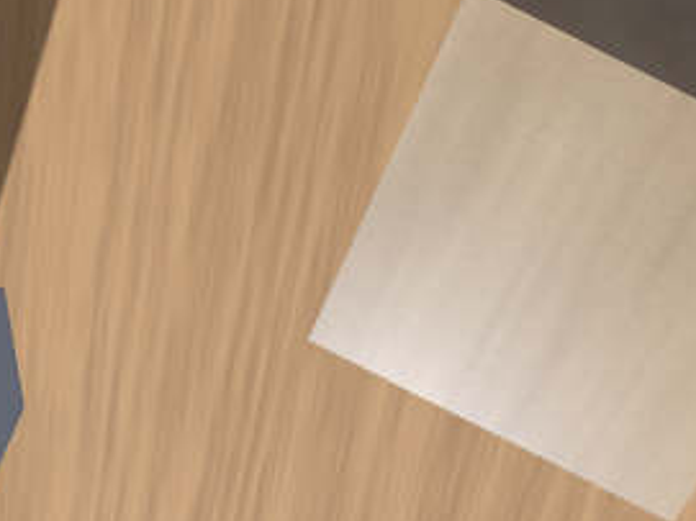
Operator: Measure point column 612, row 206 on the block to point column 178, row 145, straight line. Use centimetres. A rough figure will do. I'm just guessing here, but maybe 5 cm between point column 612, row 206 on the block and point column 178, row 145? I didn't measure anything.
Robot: 7 cm
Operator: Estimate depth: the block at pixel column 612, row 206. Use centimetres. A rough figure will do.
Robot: 13 cm
